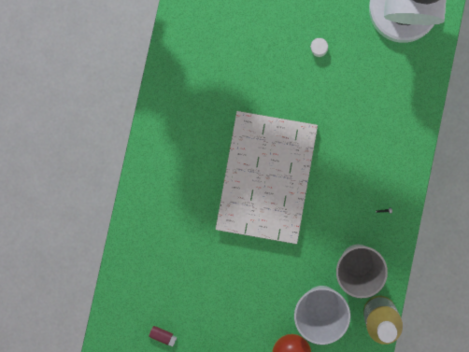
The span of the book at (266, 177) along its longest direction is 0.21 meters.
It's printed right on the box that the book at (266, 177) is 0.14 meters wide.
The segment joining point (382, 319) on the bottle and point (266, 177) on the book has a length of 0.3 meters.
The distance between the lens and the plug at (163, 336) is 1.21 meters.
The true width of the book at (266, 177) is 0.14 meters.
